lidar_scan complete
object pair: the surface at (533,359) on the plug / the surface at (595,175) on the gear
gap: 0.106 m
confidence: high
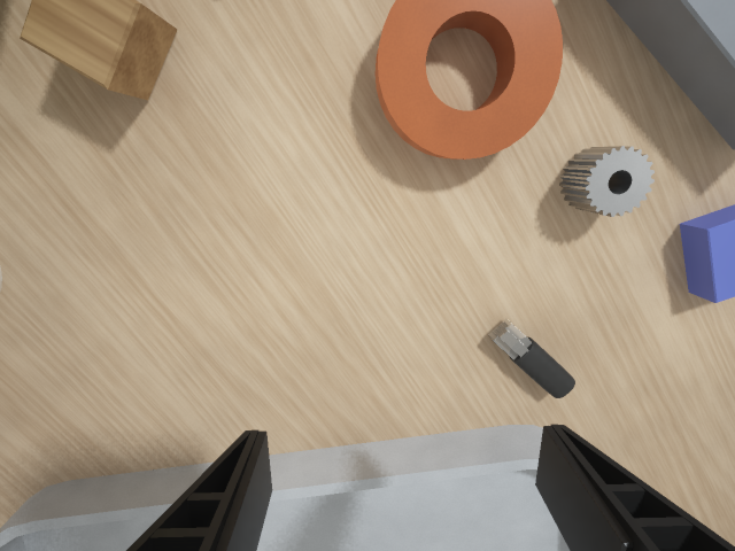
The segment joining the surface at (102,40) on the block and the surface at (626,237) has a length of 0.273 m.
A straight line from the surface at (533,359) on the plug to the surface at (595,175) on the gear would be 0.106 m long.
